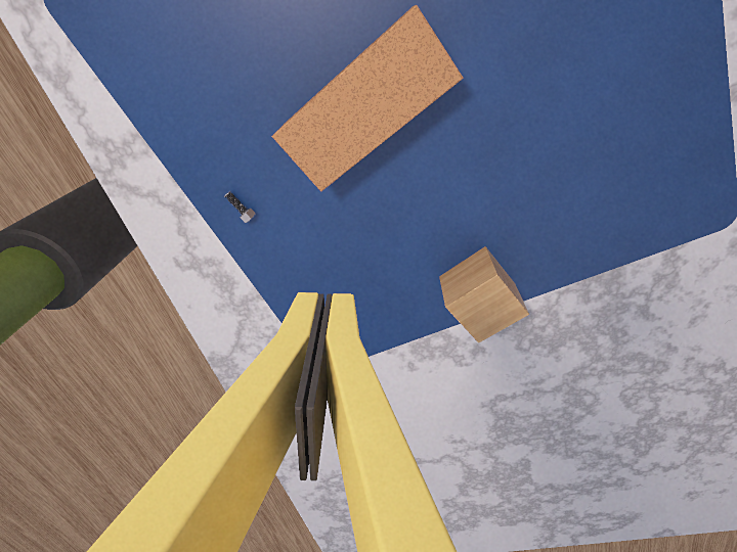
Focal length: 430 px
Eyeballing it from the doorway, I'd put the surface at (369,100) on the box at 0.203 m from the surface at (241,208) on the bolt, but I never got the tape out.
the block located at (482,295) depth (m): 0.366
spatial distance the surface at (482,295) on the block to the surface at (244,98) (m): 0.252
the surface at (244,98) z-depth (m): 0.341
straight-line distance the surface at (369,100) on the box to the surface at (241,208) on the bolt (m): 0.153
